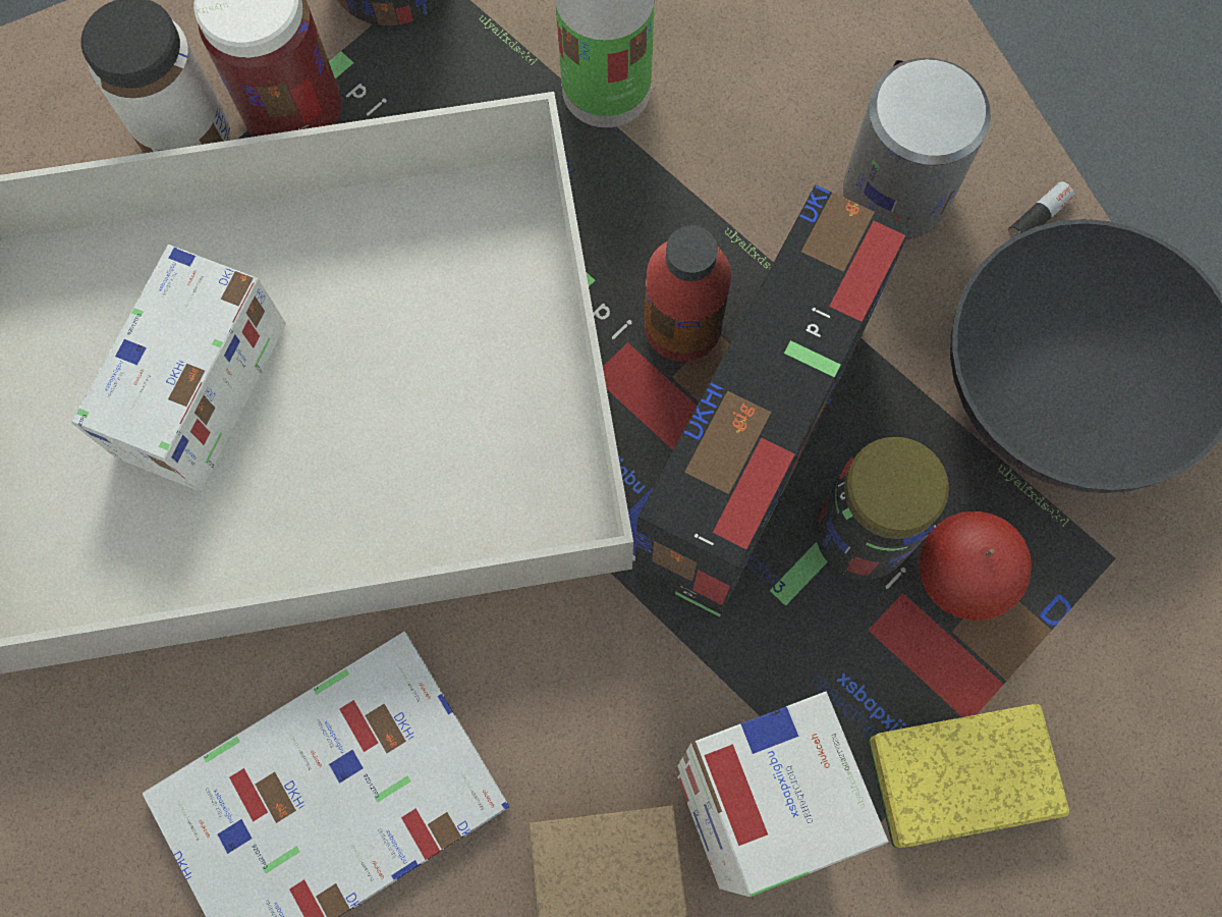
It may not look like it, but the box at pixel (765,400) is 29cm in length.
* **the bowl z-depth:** 101cm.
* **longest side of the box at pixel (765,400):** 29cm.
